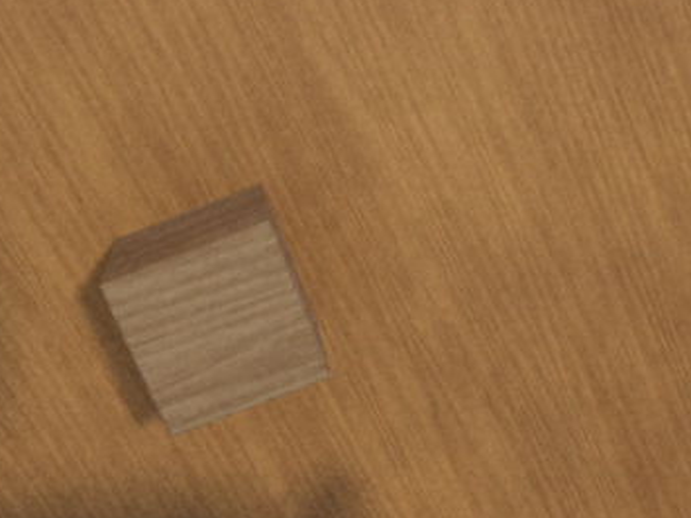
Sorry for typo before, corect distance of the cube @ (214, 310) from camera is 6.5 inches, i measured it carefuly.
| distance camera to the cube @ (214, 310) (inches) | 6.5 |
